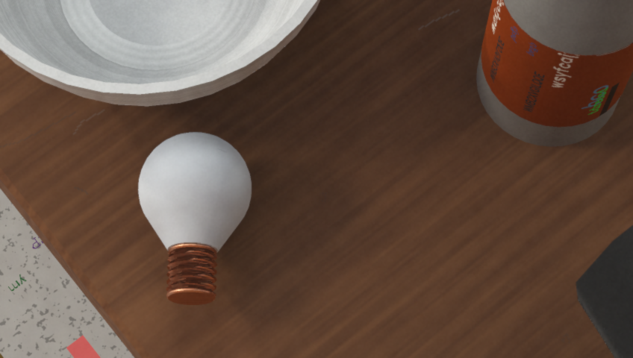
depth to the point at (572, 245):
43 centimeters.
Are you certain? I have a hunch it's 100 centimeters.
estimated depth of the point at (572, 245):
43 centimeters.
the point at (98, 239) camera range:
43.1 centimeters.
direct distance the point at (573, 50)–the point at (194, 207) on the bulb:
11 centimeters.
